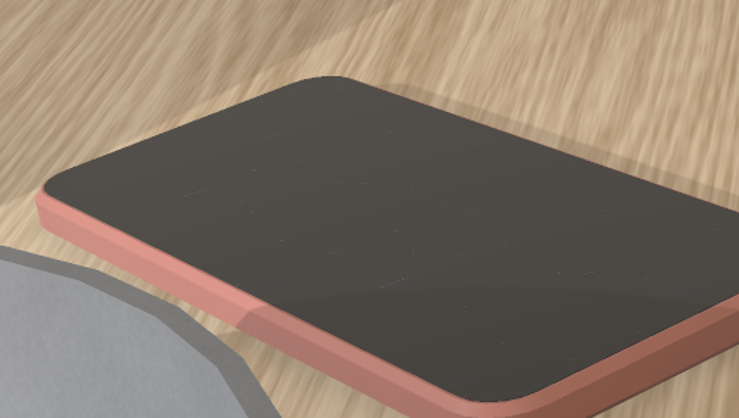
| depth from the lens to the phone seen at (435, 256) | 42.1 centimetres |
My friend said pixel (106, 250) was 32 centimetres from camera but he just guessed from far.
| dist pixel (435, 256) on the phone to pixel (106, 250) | 6.9 centimetres |
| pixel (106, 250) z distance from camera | 45.8 centimetres |
